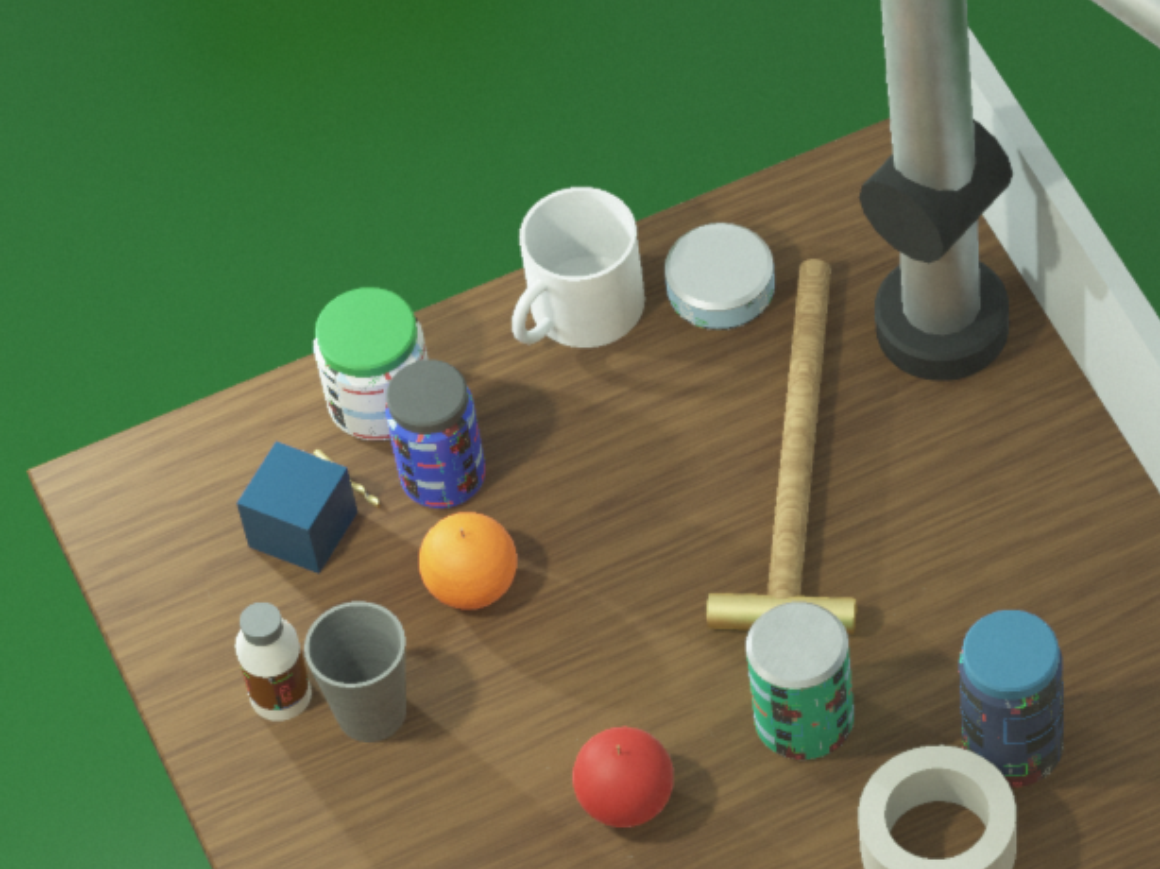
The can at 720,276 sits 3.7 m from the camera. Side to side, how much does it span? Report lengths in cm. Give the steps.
Distance from the camera ~ 370.0 cm (given)
Endpoints: (665, 276), (773, 276)
Apparent size = 773 - 665 = 108 px
Focal length ~ 4680 px
Real size = distance from the camera * apparent size / focal length = 370.0 * 108 / 4680 = 8.5 cm
